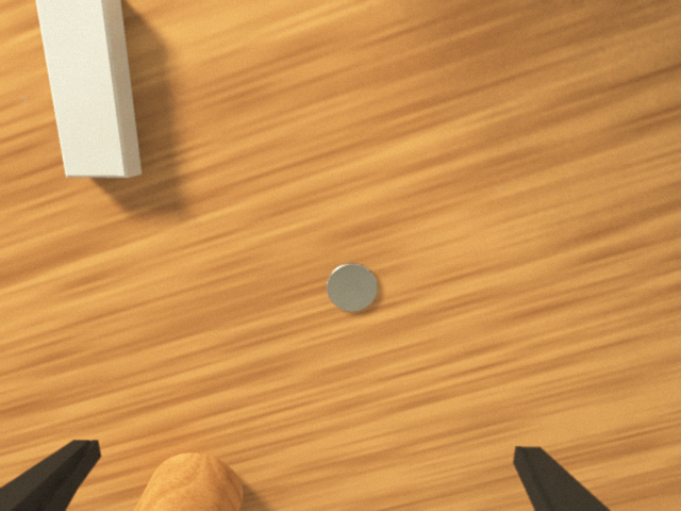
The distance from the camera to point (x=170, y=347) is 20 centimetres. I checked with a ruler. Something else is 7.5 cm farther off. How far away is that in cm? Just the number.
27.5
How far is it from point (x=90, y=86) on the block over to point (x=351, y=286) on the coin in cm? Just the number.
12
